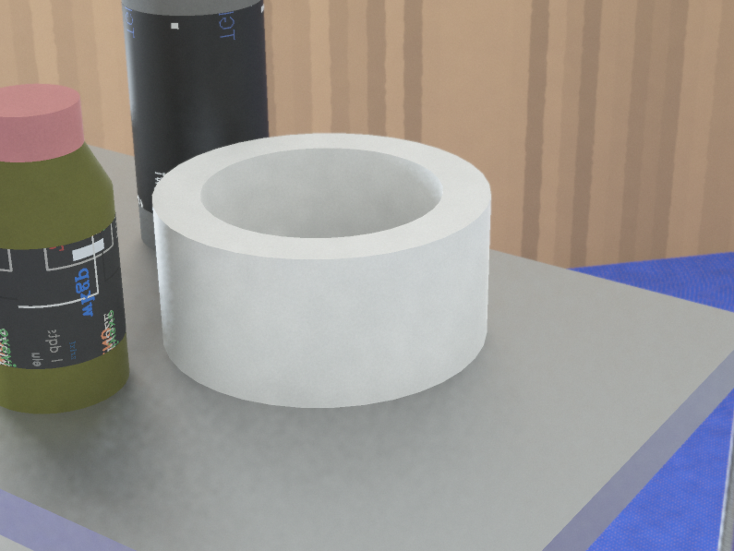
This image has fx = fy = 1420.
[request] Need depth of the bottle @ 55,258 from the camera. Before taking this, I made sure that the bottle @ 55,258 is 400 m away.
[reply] Roughly 396 millimetres. The 400 m figure must have the wrong number or unit.
